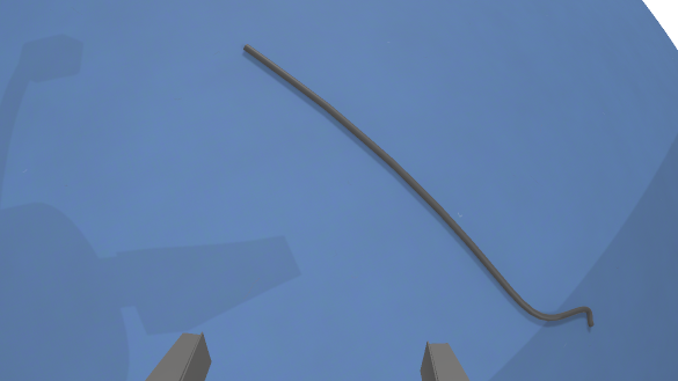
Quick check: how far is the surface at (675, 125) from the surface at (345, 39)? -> about 0.587 m
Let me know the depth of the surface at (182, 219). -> about 0.192 m
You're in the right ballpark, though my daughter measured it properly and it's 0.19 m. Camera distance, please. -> 0.19 m
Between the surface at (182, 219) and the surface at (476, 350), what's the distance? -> about 0.194 m
